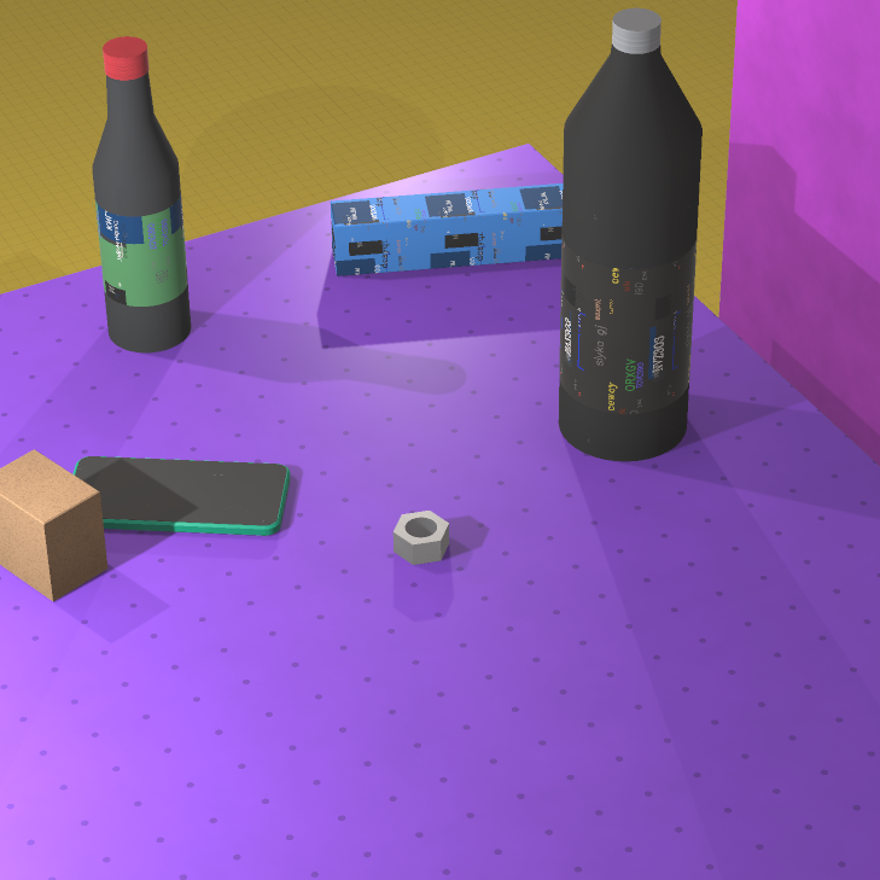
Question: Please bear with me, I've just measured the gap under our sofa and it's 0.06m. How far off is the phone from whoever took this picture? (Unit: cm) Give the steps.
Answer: True size ≈ 12.3 cm
Edges: (101, 492), (285, 500)
Size in pixels = sqrt((285 - 101)^2 + (500 - 492)^2) = 184 px
Focal length ≈ 2760 px
Distance = focal length * true size / size in pixels = 2760 * 12.3 / 184 = 184.5 cm
